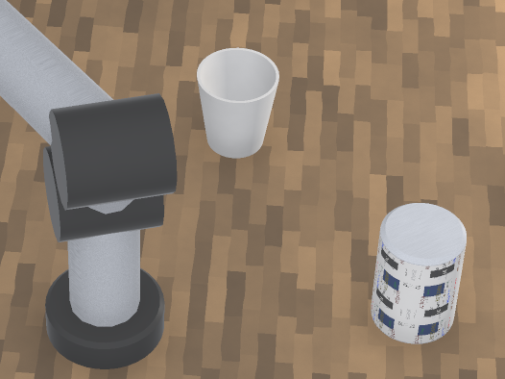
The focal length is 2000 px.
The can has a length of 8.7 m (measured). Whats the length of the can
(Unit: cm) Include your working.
8.7 m can't be right, so I'll go by the picture.
Distance from the camera ~ 174.6 cm
Opposite edges: (409, 343), (427, 203)
Span in the image = sqrt((427 - 409)**2 + (343 - 203)**2) = 141 px
Physical span = distance from the camera * span in the image / focal length = 174.6 * 141 / 2000 = 12.3 cm
